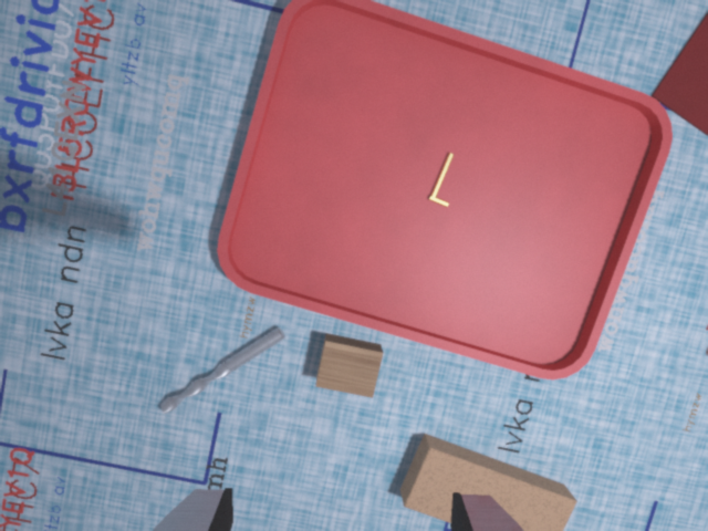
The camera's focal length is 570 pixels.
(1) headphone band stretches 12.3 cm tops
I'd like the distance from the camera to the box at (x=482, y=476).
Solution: 42 cm.
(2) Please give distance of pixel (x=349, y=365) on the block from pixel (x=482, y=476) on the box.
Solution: 13.1 cm.
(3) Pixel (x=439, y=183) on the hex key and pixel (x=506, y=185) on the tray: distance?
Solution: 5 cm.
